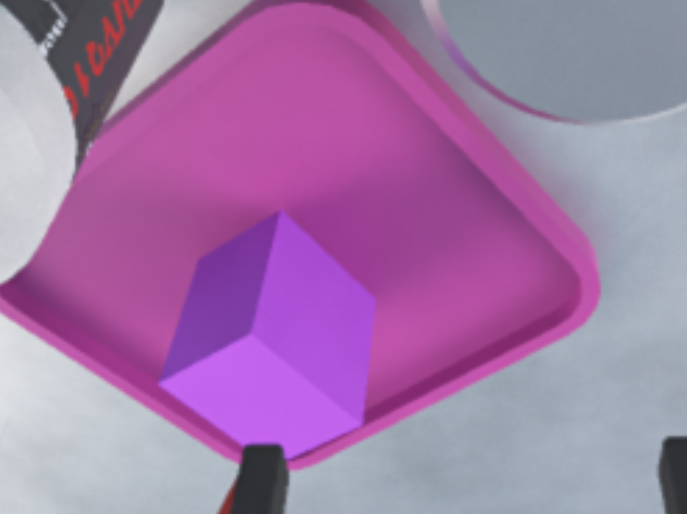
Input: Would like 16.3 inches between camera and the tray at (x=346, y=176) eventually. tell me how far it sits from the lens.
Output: Maybe 10.8 inches.
